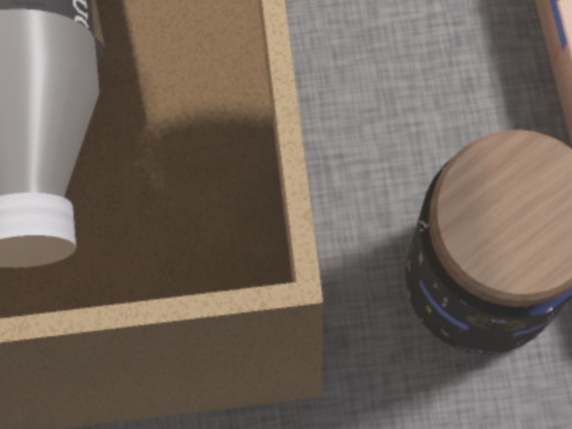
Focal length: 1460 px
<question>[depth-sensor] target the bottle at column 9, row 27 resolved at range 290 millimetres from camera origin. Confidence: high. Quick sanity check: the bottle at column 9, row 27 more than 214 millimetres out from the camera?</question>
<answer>Yep</answer>
